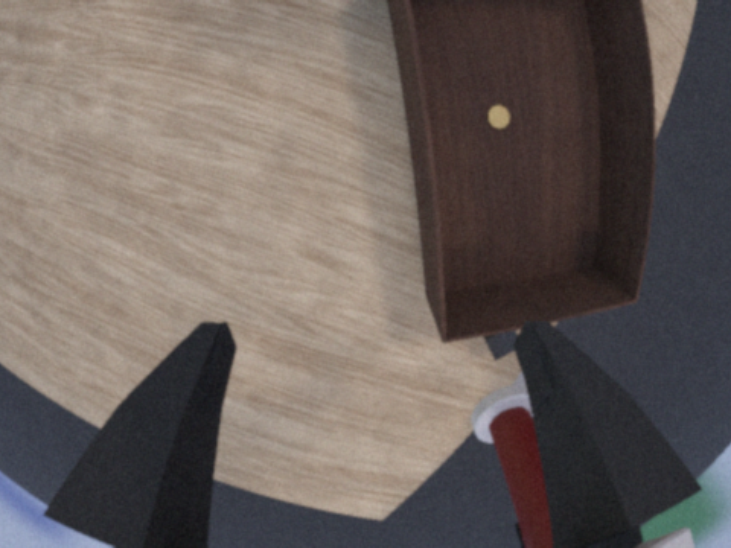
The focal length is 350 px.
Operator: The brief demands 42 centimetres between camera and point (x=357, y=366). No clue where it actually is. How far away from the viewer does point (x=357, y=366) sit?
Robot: around 35.8 centimetres
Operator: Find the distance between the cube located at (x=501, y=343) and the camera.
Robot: around 31.5 centimetres
